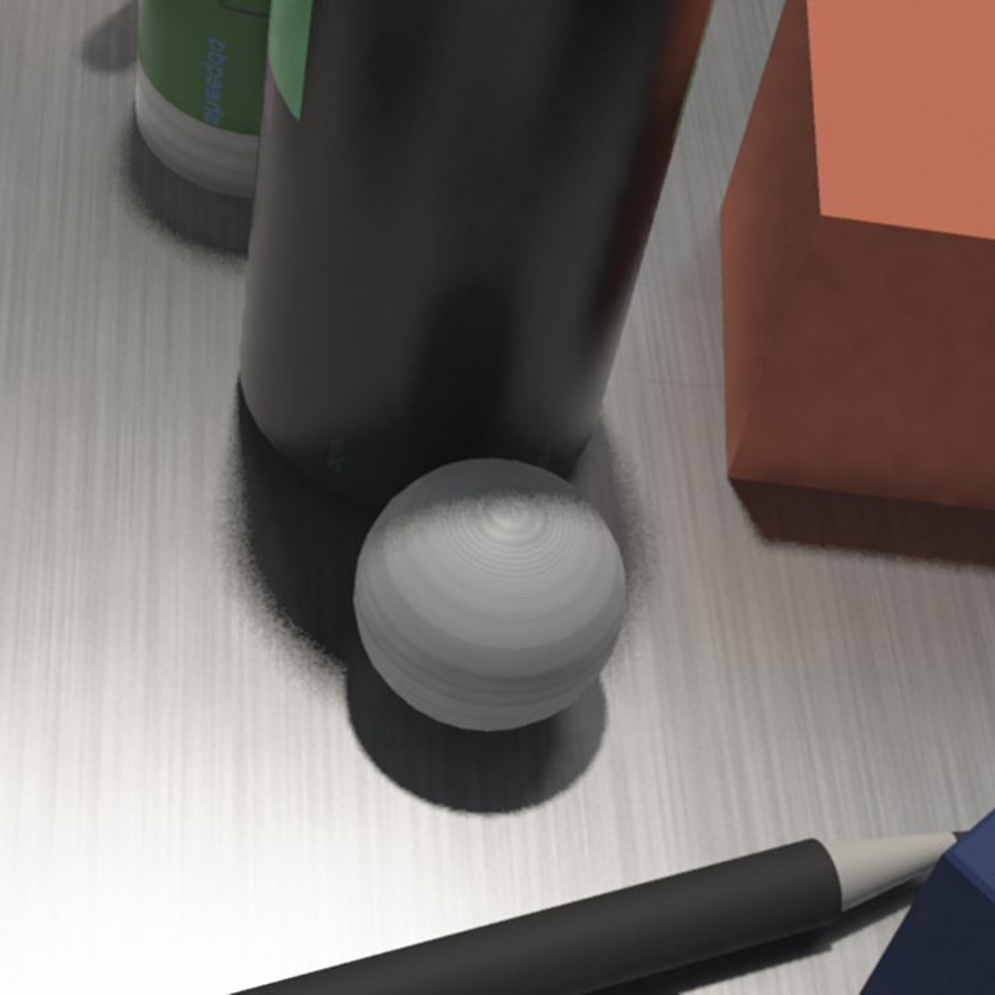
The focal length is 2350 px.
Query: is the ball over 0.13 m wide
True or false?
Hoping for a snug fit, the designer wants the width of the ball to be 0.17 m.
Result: False
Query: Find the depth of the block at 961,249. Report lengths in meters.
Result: 0.35
